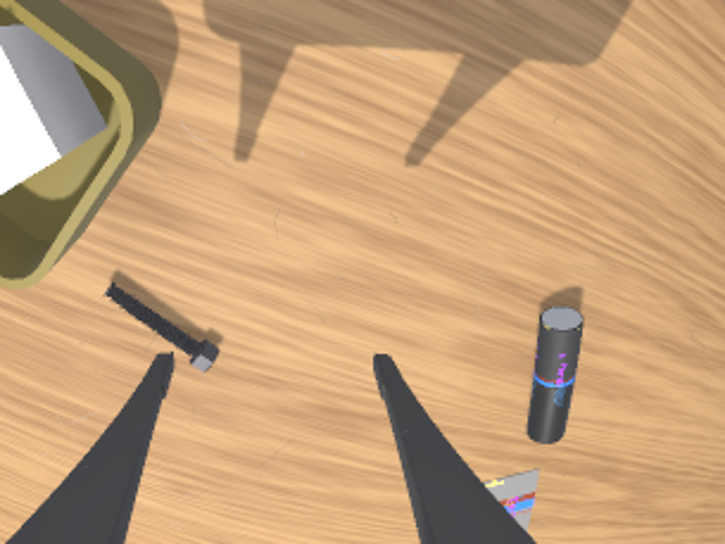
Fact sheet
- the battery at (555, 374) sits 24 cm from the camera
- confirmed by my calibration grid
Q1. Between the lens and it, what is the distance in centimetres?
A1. The stated value is 24 cm.

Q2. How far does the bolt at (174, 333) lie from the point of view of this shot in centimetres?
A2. 22 cm from the camera.

